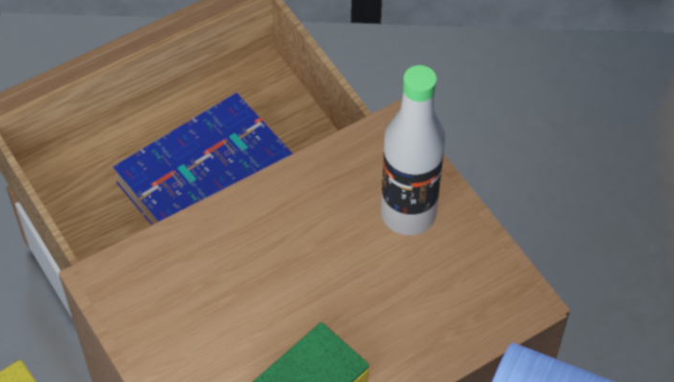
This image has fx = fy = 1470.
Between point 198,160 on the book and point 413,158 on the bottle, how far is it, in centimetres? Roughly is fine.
38 centimeters
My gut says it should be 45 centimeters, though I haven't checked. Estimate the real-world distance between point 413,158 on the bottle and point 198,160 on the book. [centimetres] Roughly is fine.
38 centimeters
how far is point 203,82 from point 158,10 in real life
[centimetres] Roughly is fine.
140 centimeters
